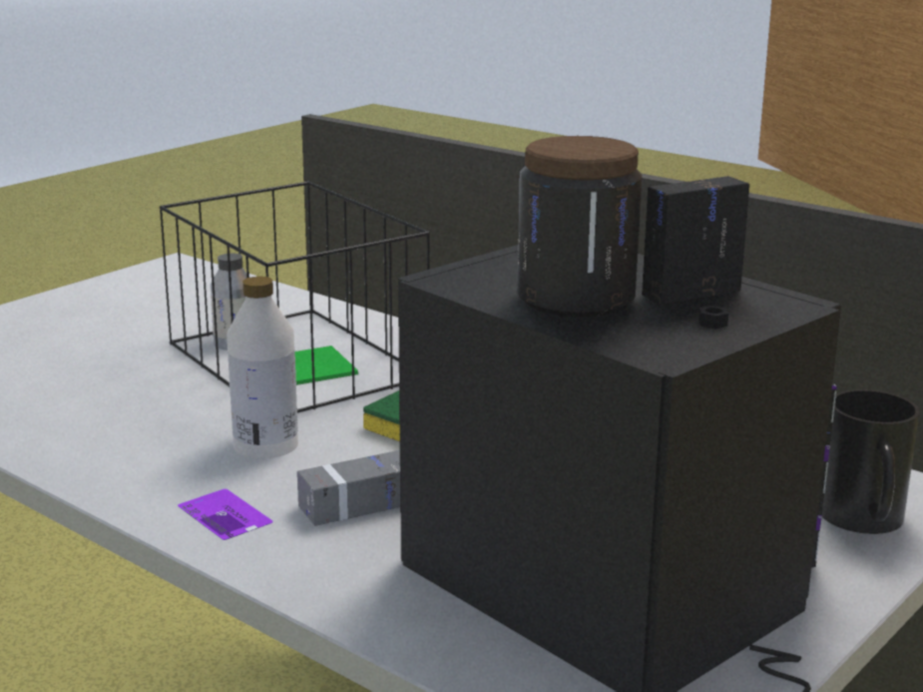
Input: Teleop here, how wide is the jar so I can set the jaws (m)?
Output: 0.09
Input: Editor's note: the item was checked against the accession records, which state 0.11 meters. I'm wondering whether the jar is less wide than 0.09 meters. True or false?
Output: false
